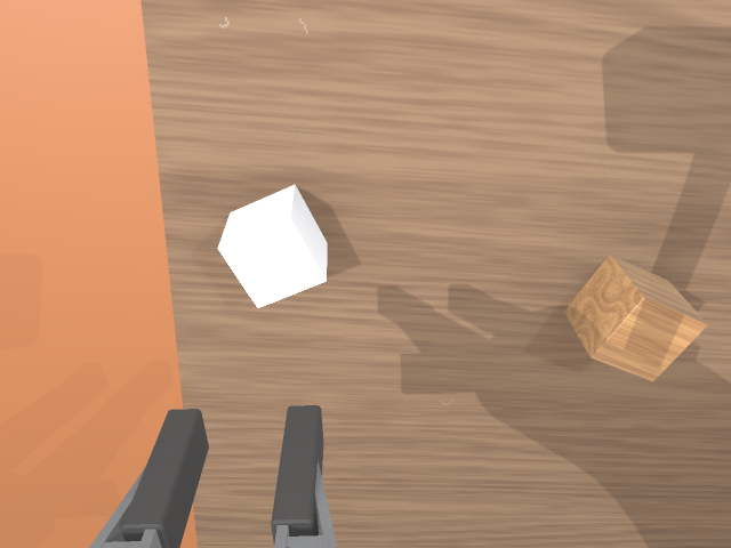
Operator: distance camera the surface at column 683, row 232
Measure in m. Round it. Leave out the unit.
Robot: 0.29
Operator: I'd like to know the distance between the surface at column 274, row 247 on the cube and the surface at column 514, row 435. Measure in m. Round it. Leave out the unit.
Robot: 0.21
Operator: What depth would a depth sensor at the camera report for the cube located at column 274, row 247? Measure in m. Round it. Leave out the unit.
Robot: 0.24
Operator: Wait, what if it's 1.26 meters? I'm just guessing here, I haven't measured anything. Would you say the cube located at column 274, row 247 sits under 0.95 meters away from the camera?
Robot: yes
